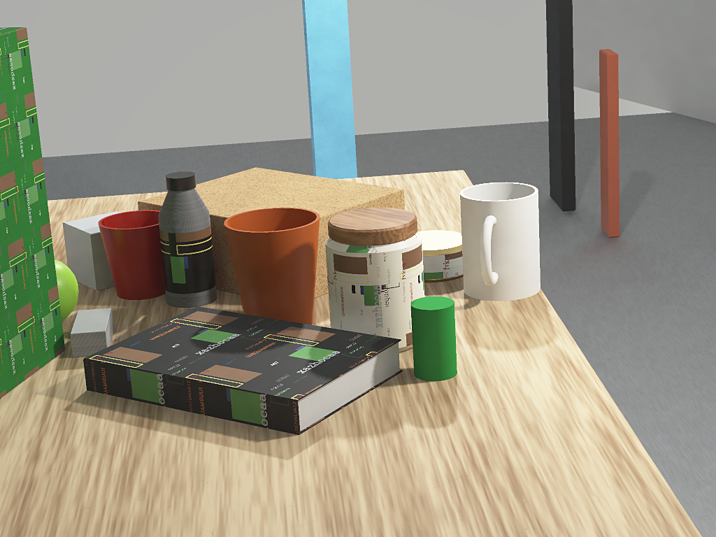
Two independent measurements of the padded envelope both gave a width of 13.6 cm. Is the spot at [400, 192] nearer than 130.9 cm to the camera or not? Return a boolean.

false

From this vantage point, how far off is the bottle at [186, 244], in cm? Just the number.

150.9

